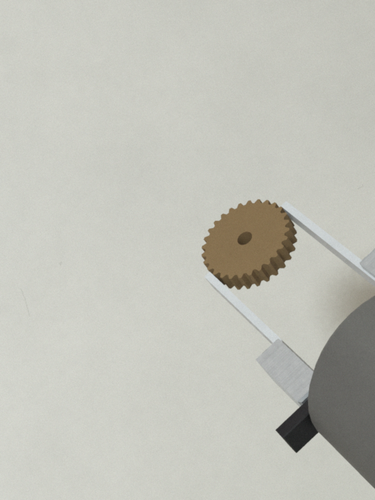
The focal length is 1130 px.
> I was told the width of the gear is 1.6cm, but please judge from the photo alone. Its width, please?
Looks like 4.6cm.
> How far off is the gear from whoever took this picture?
54.4cm.
